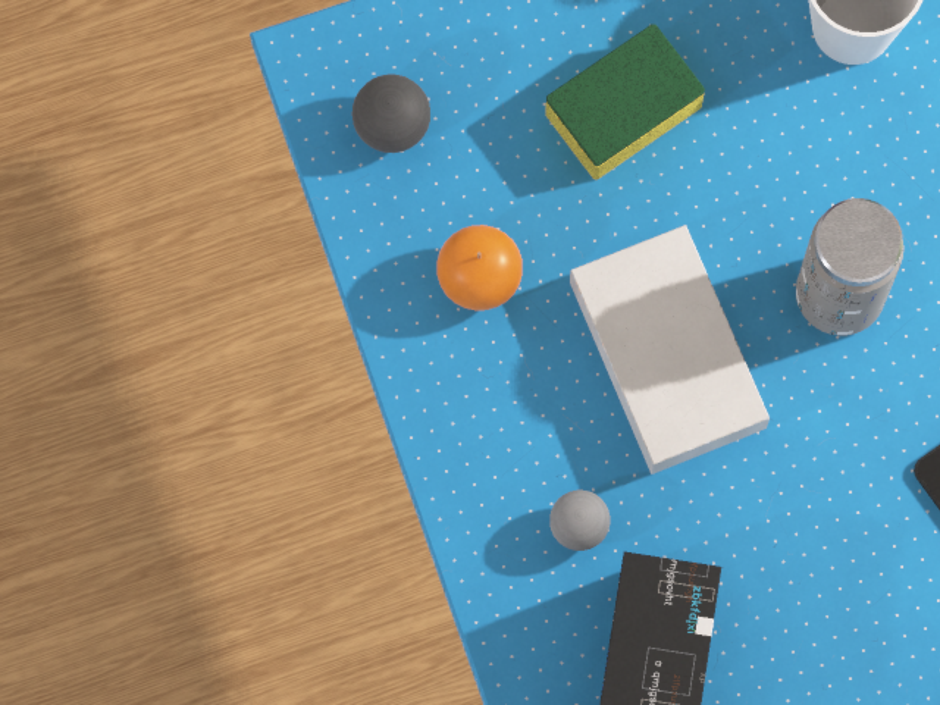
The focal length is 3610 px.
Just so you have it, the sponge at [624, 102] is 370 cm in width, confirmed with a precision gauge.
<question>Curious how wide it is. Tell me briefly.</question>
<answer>I think there's been a mix-up: it looks like 7 cm, not 370 cm.</answer>
